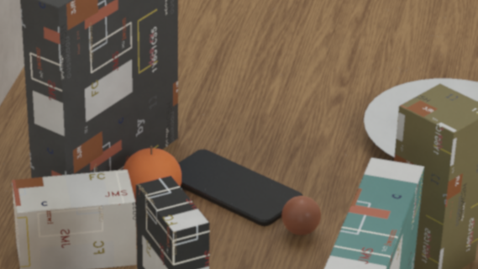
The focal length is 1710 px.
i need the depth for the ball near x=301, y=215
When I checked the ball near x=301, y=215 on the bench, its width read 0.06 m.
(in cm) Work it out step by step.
Actual size = 6.0 cm (your figure)
Opposite edges: (287, 229), (315, 201)
Apparent size = sqrt((315 - 287)^2 + (229 - 201)^2) = 40 px
Distance = focal length * actual size / apparent size = 1710 * 6.0 / 40 = 256.5 cm
